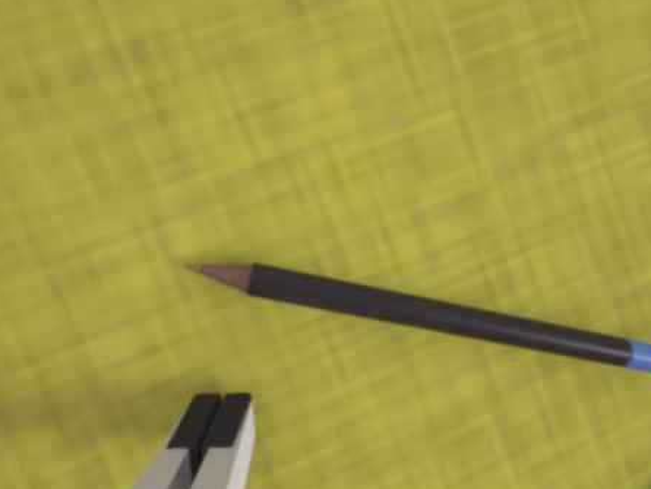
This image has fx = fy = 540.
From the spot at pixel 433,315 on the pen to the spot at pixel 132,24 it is 4.4 in.
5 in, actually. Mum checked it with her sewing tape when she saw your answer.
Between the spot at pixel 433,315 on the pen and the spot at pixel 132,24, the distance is 5 in.
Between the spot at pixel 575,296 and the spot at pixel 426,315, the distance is 2.4 in.
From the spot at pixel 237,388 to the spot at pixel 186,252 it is 1.8 in.
